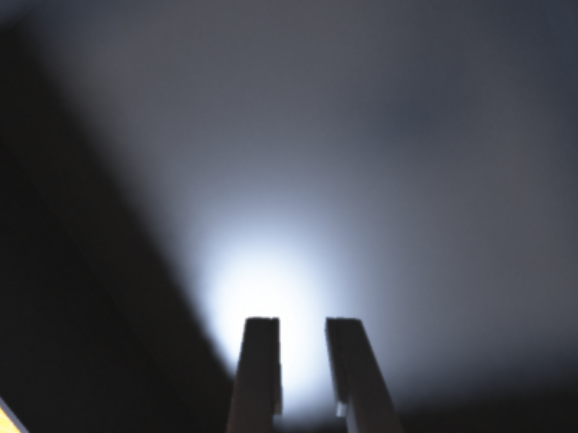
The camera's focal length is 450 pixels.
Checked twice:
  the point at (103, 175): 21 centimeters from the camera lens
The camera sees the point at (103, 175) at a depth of 21 centimeters.
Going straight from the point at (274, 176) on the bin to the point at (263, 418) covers 12 centimeters.
